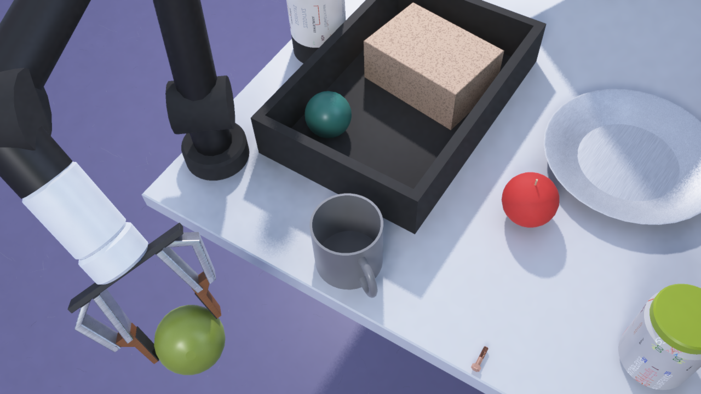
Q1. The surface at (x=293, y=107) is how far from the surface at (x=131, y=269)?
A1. 411 millimetres.

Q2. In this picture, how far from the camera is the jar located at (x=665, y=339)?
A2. 649 millimetres.

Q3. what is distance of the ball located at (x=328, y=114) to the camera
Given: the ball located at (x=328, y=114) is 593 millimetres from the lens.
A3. 593 millimetres.

